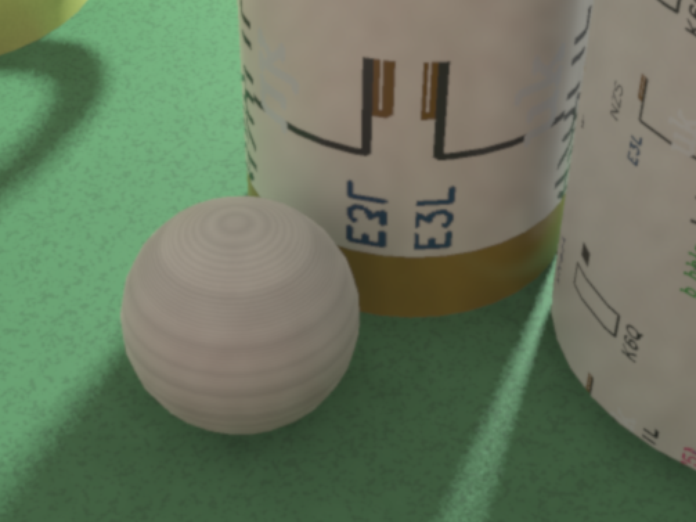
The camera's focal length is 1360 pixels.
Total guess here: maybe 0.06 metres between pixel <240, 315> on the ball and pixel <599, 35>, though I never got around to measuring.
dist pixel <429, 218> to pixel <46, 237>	0.08 metres.
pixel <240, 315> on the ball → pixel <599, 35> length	0.07 metres.
